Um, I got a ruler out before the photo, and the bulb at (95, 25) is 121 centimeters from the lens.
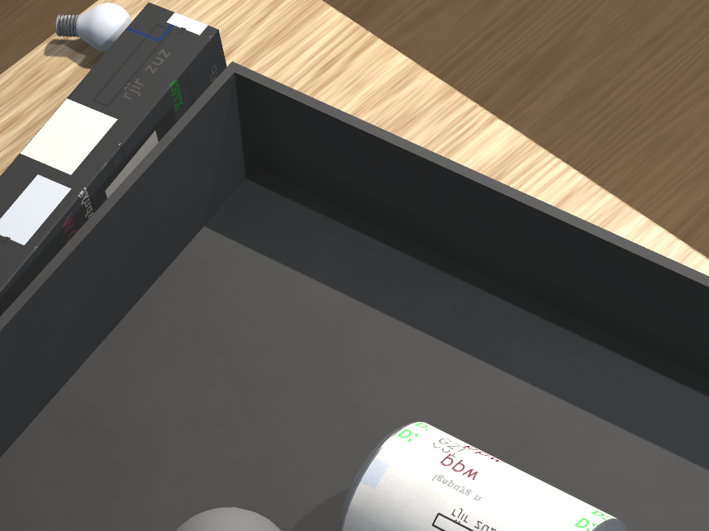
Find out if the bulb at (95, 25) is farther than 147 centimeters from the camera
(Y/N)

N.

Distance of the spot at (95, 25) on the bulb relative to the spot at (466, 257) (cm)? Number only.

19

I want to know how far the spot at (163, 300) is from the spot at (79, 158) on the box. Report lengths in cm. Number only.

7

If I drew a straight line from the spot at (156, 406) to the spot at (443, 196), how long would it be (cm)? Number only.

13

